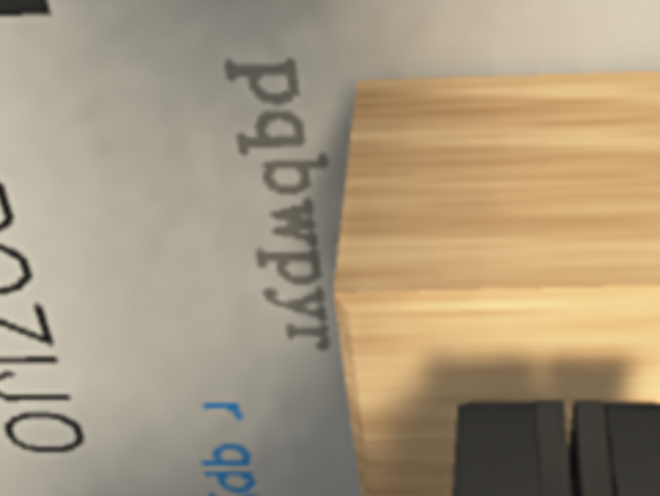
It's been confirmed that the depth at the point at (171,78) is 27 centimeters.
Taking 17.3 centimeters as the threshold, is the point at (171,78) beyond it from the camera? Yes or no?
yes

